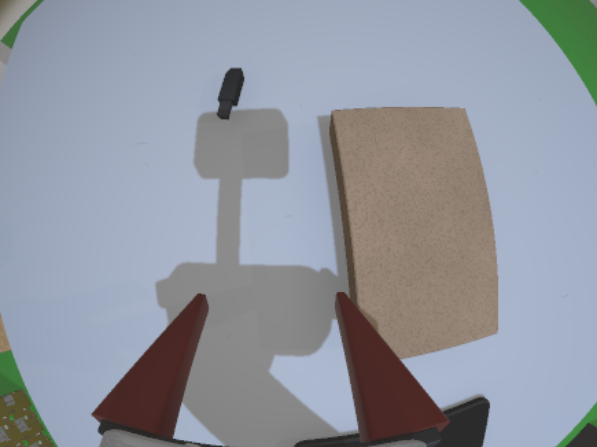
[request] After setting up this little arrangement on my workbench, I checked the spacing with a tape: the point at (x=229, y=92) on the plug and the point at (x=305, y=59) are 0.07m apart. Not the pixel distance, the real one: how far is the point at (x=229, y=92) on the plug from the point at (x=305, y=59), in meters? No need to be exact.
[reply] According to the information above, 0.07m.
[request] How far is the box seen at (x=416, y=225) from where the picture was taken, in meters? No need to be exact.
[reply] That's 0.14m.
